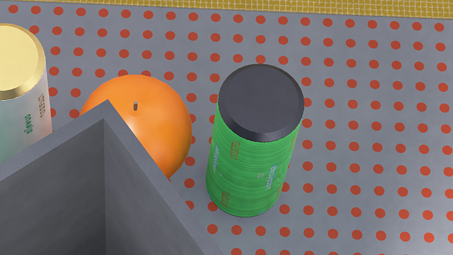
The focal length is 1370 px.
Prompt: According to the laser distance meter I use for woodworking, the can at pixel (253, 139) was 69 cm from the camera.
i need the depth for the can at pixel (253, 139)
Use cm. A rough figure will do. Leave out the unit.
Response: 69

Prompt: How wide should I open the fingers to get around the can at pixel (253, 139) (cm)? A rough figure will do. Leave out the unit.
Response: 4

